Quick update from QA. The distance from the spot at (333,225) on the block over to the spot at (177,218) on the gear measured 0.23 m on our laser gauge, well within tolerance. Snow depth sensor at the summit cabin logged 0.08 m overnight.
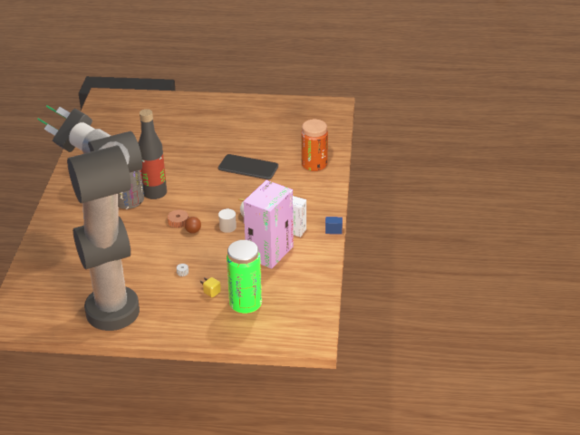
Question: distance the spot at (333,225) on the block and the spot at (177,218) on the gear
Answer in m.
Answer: 0.23 m

